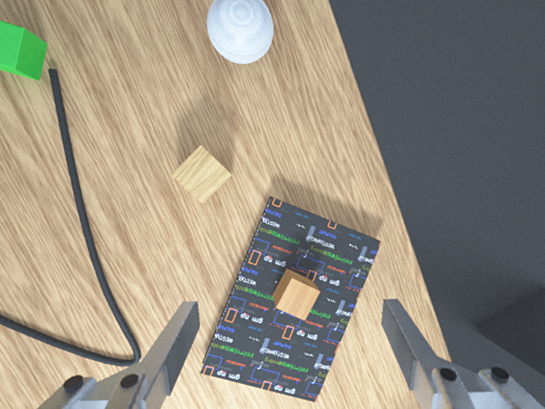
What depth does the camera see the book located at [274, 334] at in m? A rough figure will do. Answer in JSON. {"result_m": 0.32}
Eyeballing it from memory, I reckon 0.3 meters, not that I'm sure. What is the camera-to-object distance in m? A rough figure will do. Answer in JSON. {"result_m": 0.32}
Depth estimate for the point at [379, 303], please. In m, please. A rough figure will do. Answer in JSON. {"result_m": 0.35}
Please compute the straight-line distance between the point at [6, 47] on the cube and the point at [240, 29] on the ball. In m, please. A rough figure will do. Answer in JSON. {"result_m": 0.18}
